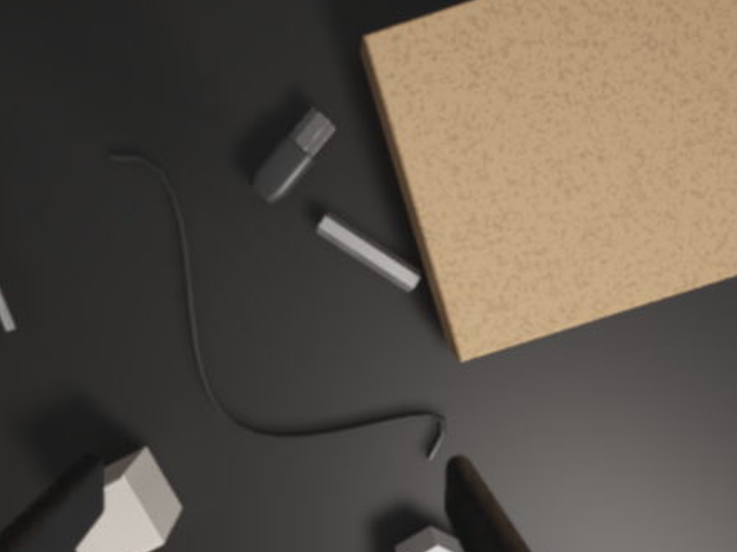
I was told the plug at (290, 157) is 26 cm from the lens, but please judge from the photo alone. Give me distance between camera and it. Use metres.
0.23 m
